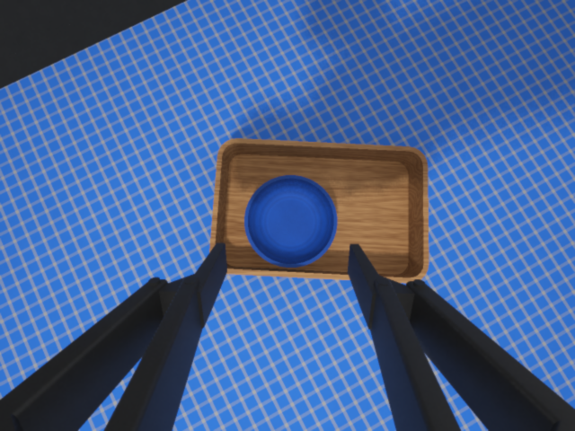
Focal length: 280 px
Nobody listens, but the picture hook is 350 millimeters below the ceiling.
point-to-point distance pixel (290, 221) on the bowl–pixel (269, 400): 159 millimeters
